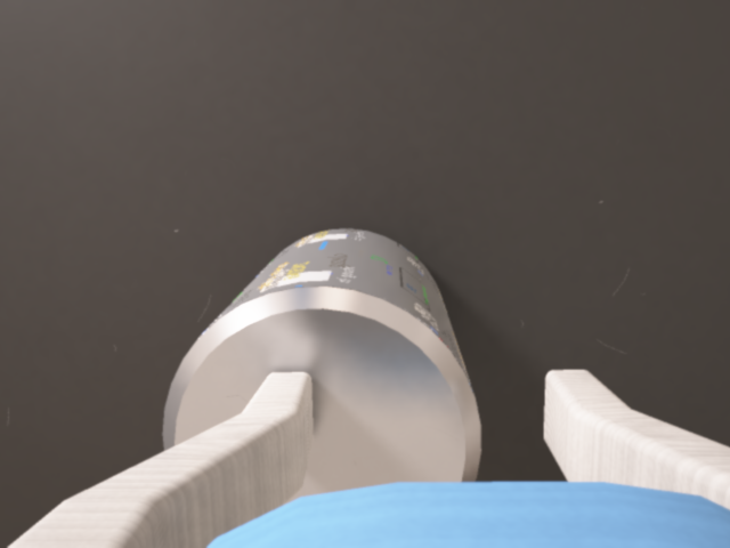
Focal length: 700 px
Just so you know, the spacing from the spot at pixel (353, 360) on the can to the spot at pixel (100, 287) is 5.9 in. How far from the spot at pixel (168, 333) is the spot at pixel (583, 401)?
7 in
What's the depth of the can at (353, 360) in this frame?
6.1 in
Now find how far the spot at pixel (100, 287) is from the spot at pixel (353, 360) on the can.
5.9 in
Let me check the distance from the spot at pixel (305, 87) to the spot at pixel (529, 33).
3.2 in
